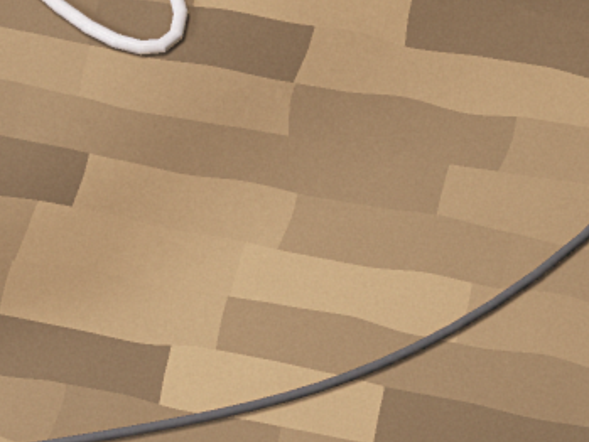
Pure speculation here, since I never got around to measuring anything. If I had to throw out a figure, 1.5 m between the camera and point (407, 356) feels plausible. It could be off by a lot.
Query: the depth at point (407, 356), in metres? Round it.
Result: 1.8 m from the camera.
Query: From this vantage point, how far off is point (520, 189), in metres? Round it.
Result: I'd estimate 1.9 m.
